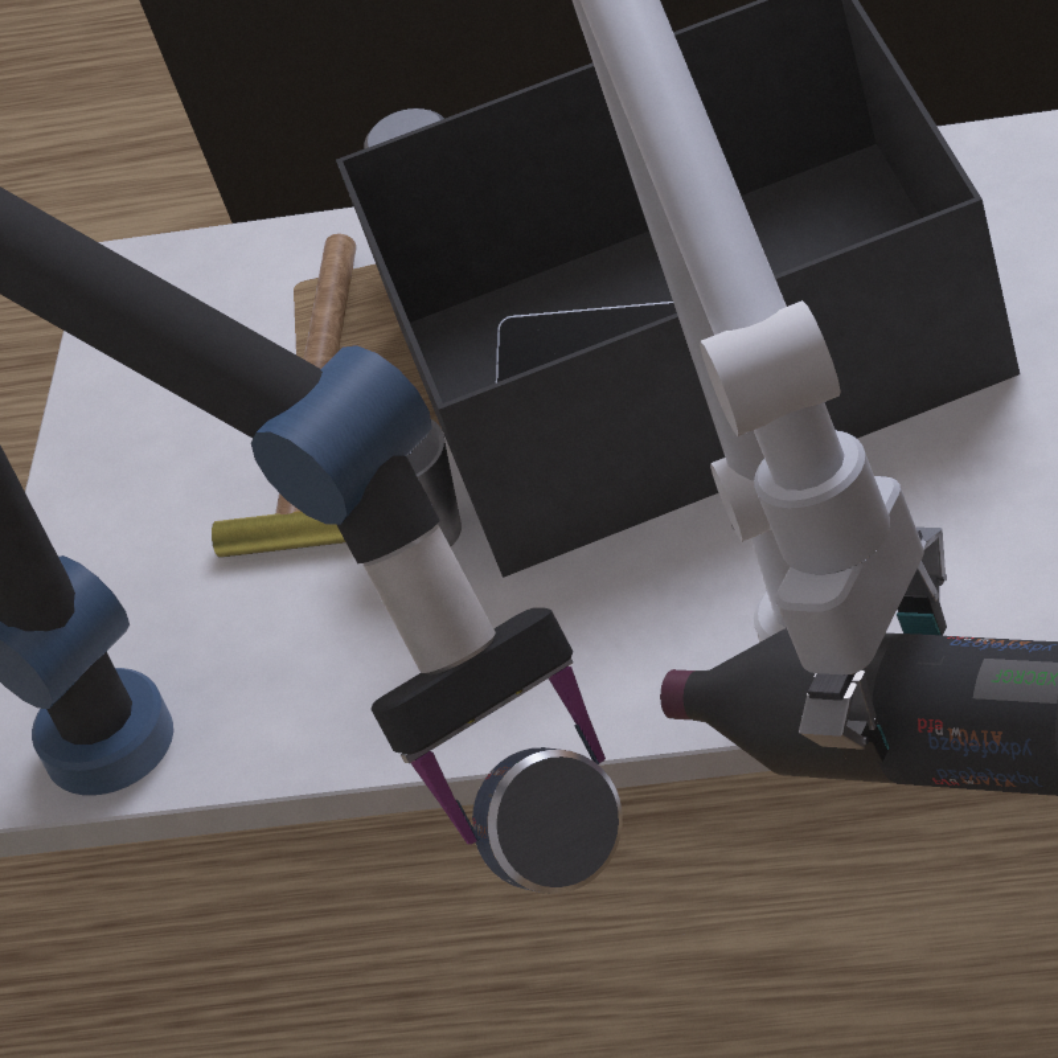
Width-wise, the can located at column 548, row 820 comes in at 9 centimeters.
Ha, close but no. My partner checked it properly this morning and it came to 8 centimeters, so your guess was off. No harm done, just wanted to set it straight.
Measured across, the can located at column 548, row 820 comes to 8 centimeters.
